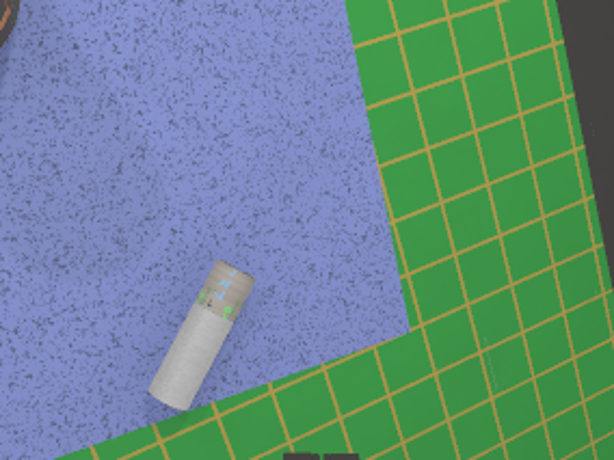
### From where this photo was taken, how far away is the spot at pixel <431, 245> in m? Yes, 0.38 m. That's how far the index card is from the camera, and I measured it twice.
roughly 0.355 m

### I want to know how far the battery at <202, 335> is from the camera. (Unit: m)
roughly 0.294 m

